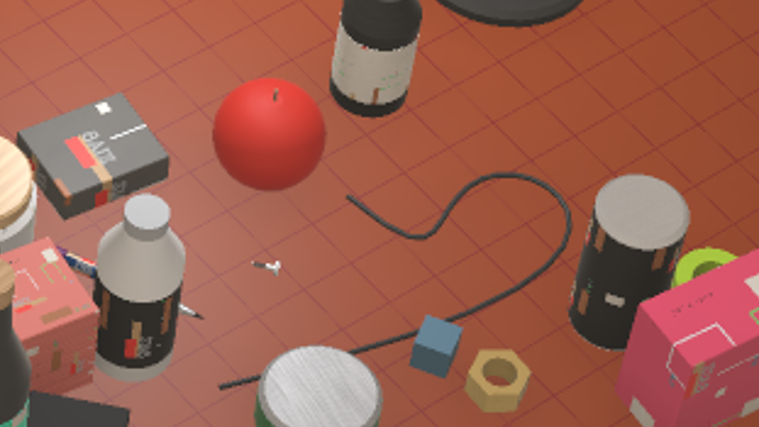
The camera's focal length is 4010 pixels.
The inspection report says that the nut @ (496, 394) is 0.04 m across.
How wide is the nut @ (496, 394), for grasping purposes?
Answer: 0.04 m
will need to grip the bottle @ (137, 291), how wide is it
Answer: approximately 0.05 m
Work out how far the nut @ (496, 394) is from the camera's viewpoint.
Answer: approximately 2.71 m
